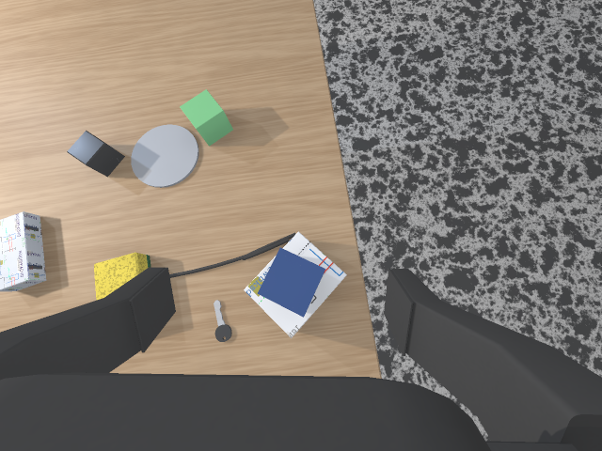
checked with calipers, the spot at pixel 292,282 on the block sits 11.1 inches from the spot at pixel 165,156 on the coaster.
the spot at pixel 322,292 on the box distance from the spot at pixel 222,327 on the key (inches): 5.3
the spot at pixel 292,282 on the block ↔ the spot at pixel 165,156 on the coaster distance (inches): 11.1
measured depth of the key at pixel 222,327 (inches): 12.5
